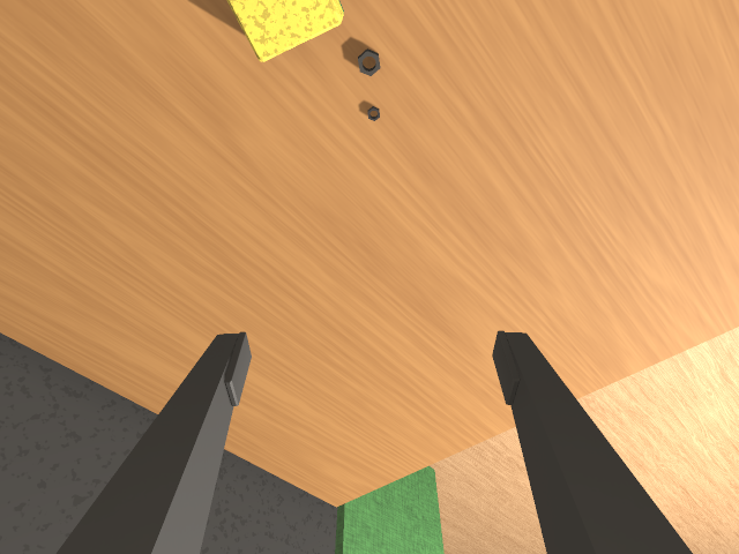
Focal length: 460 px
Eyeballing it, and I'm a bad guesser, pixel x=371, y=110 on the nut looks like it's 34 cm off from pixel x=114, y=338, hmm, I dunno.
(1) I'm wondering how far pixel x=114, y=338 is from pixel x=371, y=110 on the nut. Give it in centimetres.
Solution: 40.9 cm
